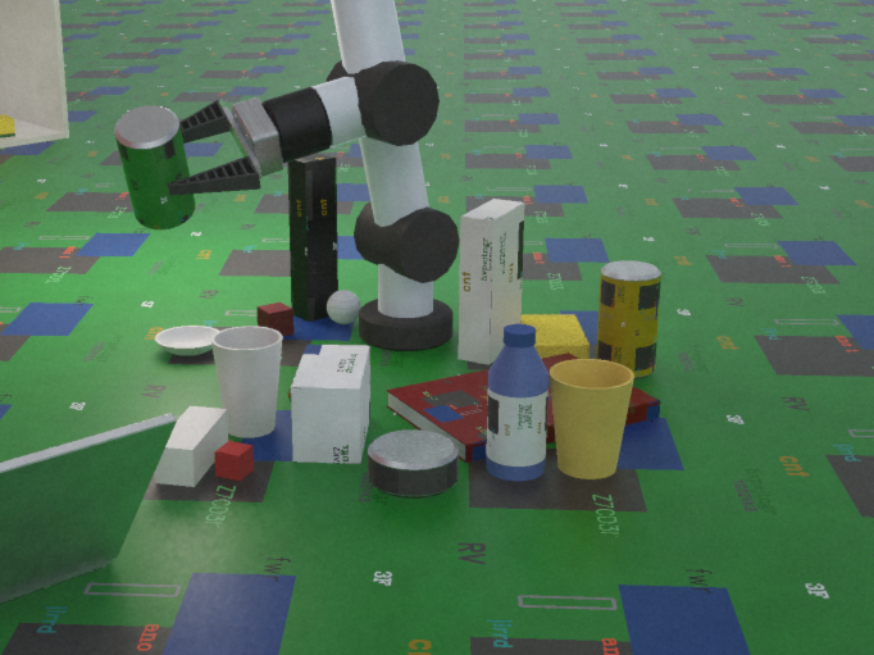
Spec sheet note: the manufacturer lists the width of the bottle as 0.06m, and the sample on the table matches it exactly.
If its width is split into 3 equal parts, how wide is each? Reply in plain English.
That comes to 0.02m.
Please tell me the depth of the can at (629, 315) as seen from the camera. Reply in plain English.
The range from the camera to the can at (629, 315) is 1.69m.
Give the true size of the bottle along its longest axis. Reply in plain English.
The overall length of the bottle works out to 0.17m.
